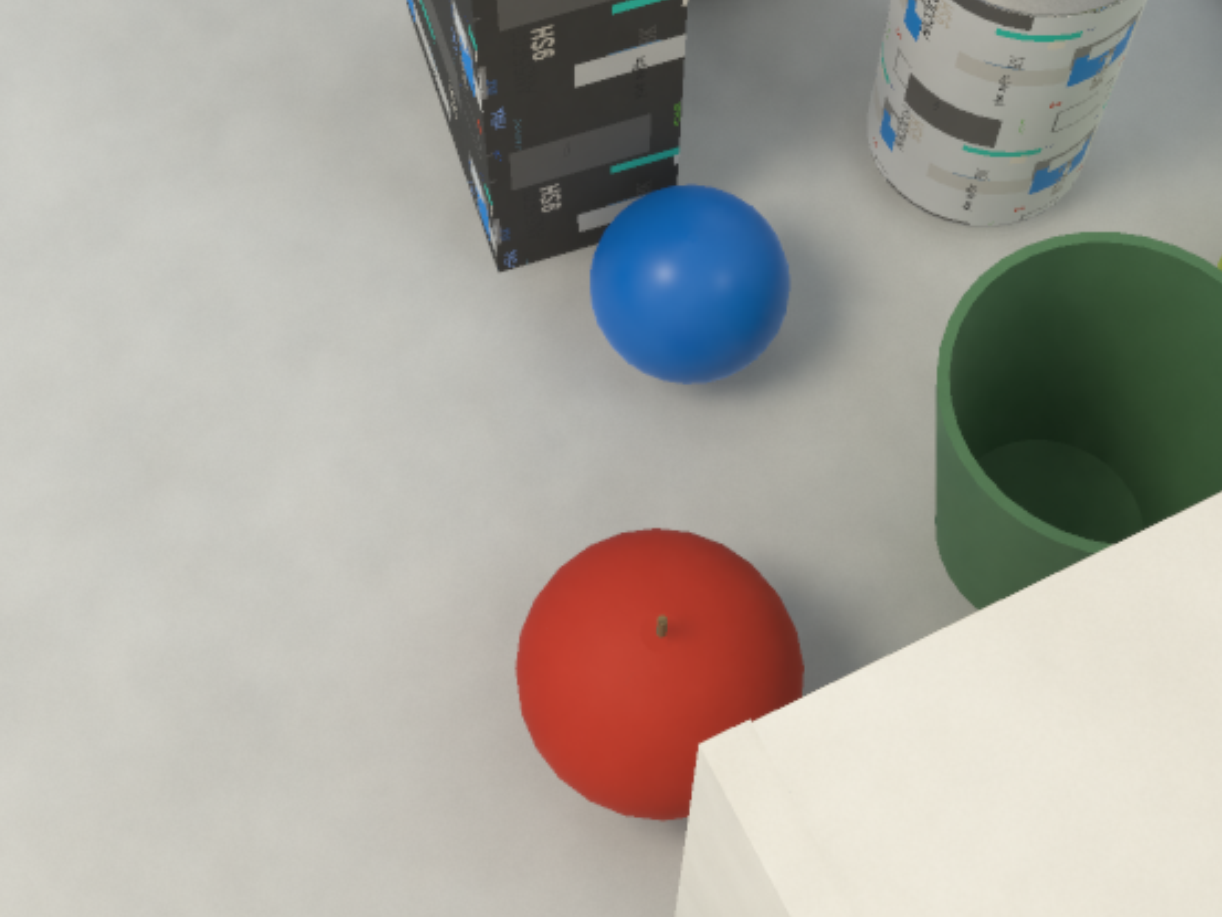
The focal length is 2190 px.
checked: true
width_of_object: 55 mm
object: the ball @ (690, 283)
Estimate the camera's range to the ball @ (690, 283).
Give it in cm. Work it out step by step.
Physical size: about 5.5 cm, as given
Opposite edges: (591, 285), (789, 285)
Size in pixels = 789 - 591 = 198 px
Depth = focal length * physical size / size in pixels = 2190 * 5.5 / 198 = 60.8 cm
